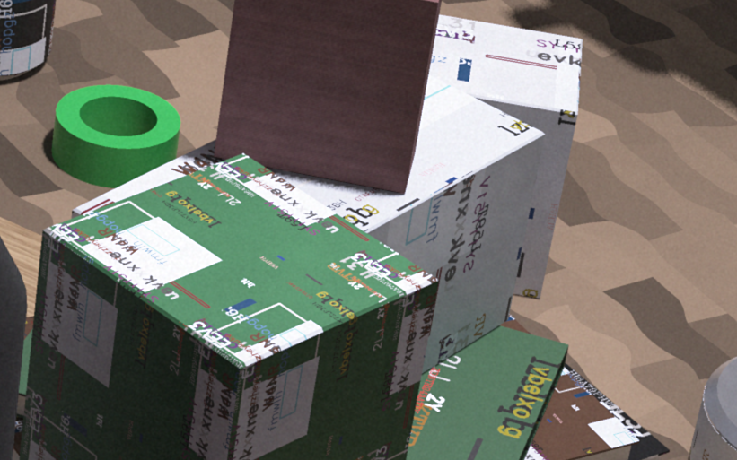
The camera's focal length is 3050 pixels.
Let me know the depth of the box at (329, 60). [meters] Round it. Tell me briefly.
Maybe 0.99 meters.
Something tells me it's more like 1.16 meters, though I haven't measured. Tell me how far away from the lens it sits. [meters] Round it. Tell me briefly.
Looks like 0.99 meters.
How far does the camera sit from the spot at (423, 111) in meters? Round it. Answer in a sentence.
That's 1.06 meters.
